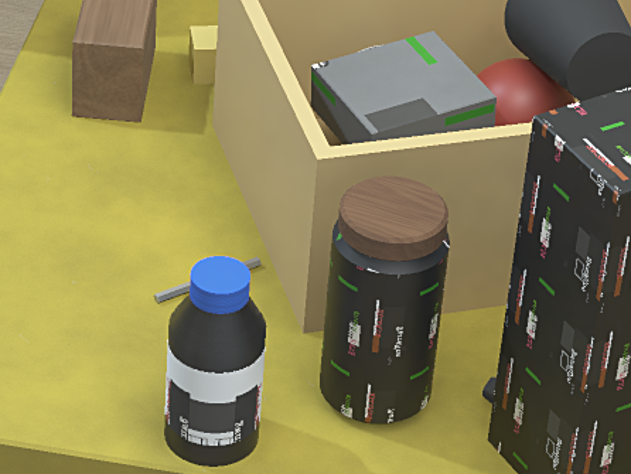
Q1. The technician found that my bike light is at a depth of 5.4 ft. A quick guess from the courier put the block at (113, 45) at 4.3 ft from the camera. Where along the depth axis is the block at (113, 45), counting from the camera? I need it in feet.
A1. The distance from the camera to the block at (113, 45) is 5.1 ft.

